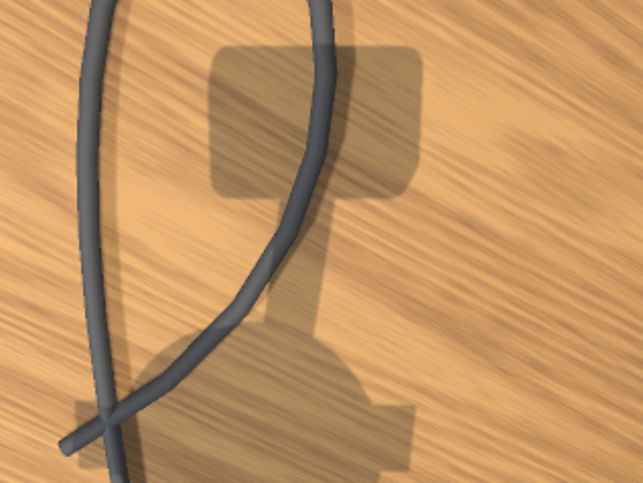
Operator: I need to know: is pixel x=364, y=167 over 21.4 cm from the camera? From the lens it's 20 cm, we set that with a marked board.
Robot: No
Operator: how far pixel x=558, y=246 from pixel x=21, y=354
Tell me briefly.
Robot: It comes to 15.5 cm.
